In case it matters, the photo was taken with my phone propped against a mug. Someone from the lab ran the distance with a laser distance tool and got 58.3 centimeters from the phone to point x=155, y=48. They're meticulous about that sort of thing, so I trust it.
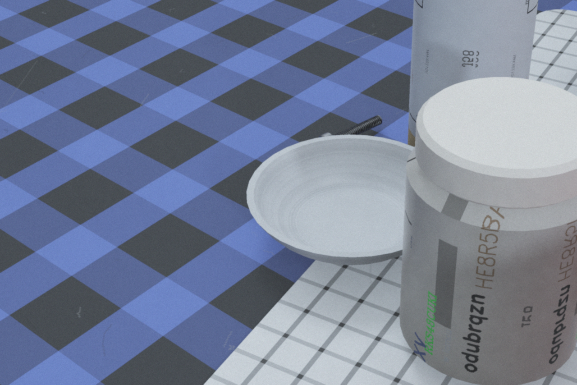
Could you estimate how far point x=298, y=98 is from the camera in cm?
53.2 centimeters.
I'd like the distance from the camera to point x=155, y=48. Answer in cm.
58.3 centimeters.
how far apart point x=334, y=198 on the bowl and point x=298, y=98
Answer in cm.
9.6 centimeters.
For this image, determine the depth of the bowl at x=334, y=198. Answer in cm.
45.2 centimeters.
